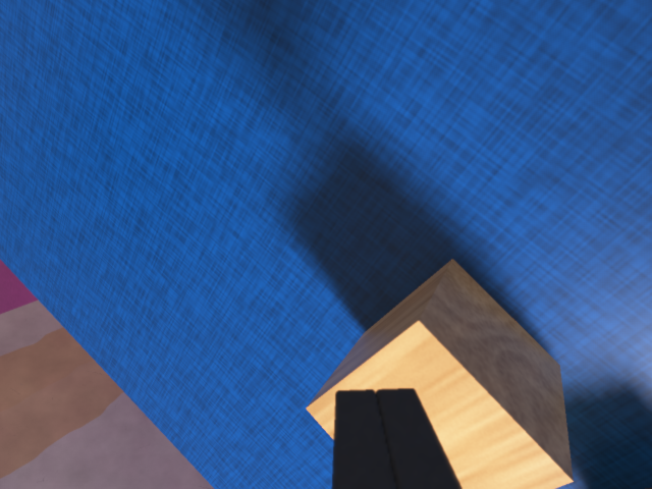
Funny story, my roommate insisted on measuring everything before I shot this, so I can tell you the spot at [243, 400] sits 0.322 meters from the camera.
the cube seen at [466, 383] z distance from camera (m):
0.148
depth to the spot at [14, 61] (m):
0.331
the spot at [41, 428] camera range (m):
0.673
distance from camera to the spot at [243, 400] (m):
0.322
